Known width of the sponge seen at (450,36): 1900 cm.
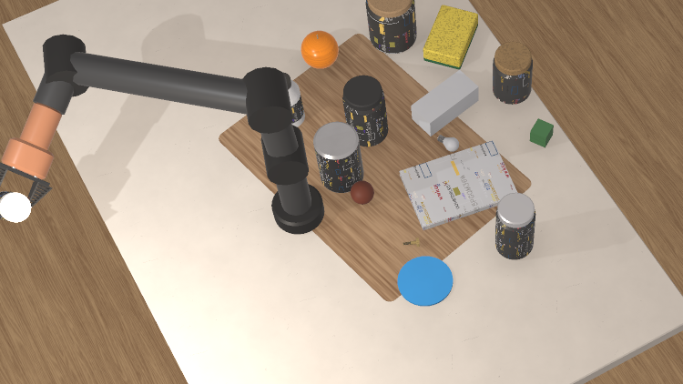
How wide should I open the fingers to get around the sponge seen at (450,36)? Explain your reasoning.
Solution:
1900 cm can't be right, so I'll go by the picture.
Distance from the camera ≈ 223.7 cm
Endpoints: (431, 29), (469, 44)
Apparent span = √((469 - 431)² + (44 - 29)²) = 41 px
Focal length ≈ 1260 px
Actual span = distance from the camera × apparent span / focal length = 223.7 × 41 / 1260 = 7.3 cm
